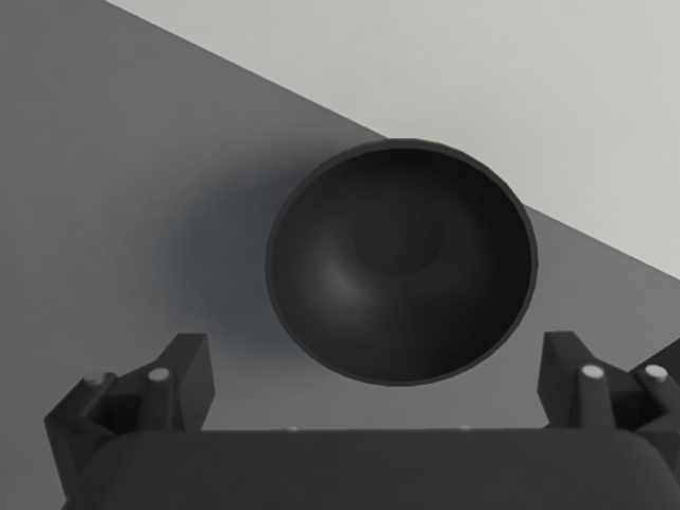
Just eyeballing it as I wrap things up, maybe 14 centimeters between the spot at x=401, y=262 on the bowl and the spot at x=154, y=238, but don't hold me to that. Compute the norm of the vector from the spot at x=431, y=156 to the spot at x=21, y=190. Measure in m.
~0.209 meters.
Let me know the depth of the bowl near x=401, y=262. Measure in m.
~0.325 meters.
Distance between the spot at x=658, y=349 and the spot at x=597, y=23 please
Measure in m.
~0.188 meters.
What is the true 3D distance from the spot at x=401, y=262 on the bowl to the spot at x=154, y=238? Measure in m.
~0.131 meters.
